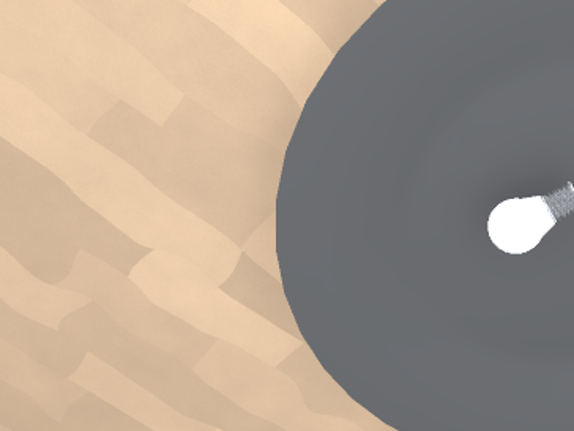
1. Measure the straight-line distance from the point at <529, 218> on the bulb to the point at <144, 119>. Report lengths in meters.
Approximately 0.151 m.
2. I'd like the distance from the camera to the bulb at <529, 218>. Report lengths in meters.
Roughly 0.253 m from the viewpoint.
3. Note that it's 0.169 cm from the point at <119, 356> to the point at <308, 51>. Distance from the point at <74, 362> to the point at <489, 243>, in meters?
Estimated: 0.199 m.
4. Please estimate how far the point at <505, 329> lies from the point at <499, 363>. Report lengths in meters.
Just about 0.018 m.
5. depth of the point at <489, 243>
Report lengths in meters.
Around 0.279 m.
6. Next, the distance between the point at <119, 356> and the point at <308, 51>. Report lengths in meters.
About 0.169 m, going by the photo. Is 0.169 cm a typo?
